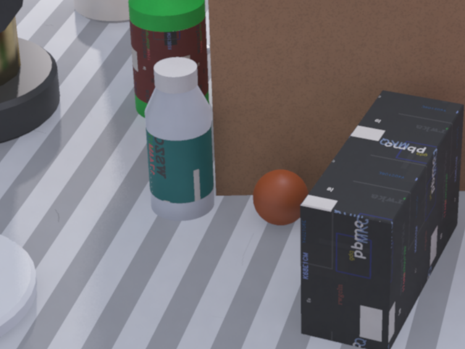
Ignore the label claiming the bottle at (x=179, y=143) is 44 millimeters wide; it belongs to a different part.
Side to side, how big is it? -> Roughly 46 millimeters.
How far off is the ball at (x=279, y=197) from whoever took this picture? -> Looks like 1035 millimeters.
